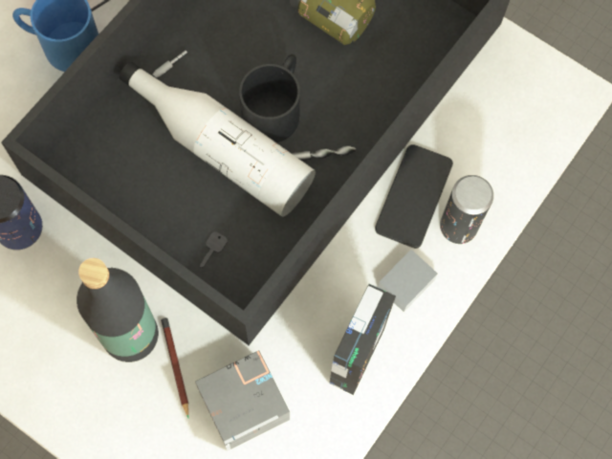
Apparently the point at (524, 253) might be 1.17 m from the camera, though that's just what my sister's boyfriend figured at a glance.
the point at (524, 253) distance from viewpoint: 2.23 m
